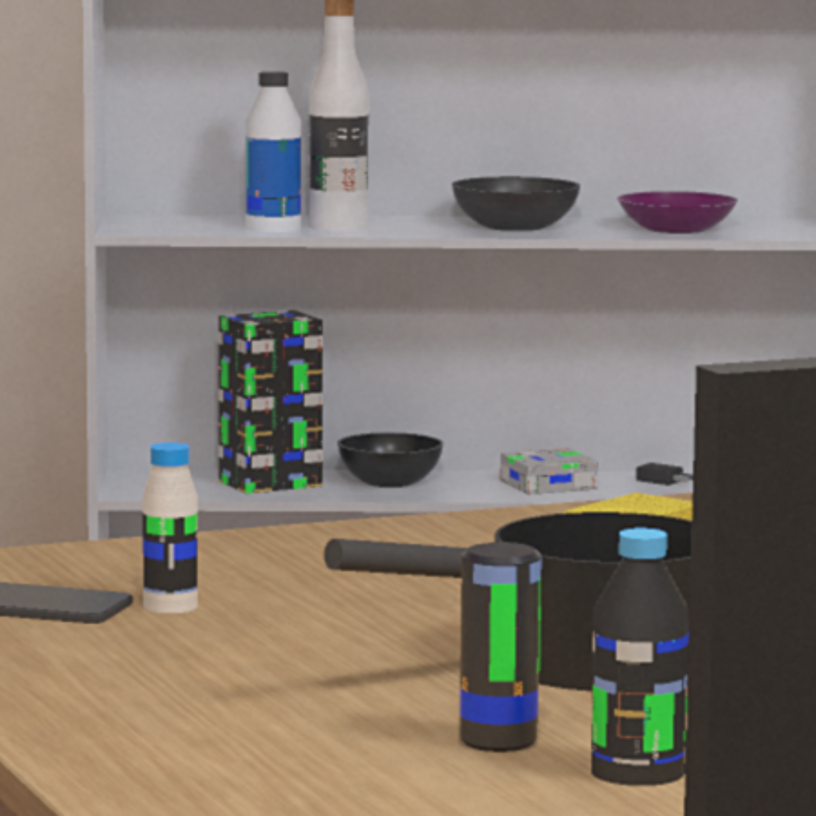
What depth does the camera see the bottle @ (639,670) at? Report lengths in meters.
2.37 meters
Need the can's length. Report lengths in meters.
0.14 meters
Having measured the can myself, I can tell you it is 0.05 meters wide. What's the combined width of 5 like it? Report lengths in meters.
0.25 meters
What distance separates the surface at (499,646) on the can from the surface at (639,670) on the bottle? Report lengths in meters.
0.11 meters
